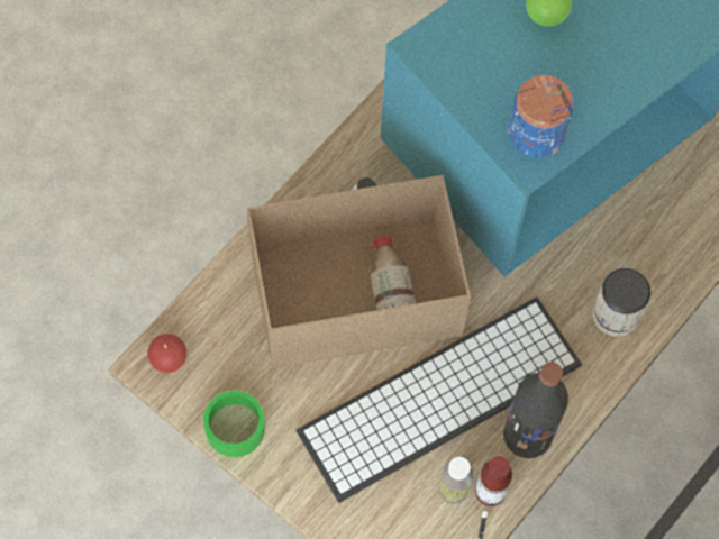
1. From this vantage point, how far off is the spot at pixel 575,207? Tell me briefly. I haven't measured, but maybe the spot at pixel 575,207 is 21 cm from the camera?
The spot at pixel 575,207 sits 280 cm from the camera.
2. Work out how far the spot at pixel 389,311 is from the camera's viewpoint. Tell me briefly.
Along the camera's viewing axis, the spot at pixel 389,311 is 256 cm out.
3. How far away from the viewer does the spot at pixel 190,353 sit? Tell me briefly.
The spot at pixel 190,353 is at a depth of 271 cm.
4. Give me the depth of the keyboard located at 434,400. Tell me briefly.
The depth of the keyboard located at 434,400 is 267 cm.
